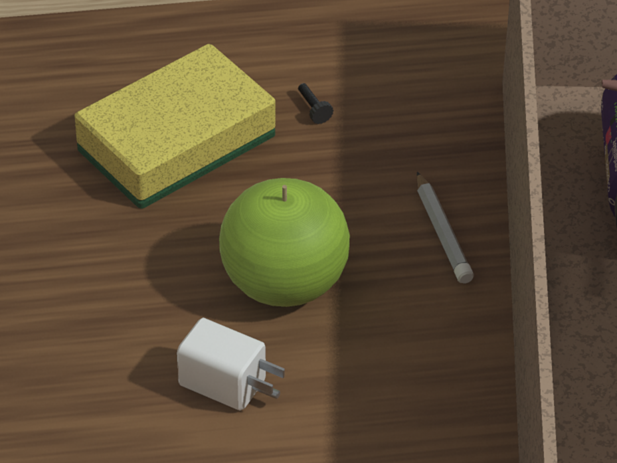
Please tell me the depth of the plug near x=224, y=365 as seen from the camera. 1.28m
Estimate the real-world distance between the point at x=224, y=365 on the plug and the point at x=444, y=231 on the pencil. 0.17m
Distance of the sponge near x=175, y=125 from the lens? 1.41m
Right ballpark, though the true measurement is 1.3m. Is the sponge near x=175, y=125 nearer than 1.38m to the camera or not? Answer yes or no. Yes
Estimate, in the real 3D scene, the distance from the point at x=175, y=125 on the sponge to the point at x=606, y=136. 0.23m
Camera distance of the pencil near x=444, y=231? 1.27m
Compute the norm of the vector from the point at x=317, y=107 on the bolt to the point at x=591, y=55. 0.15m
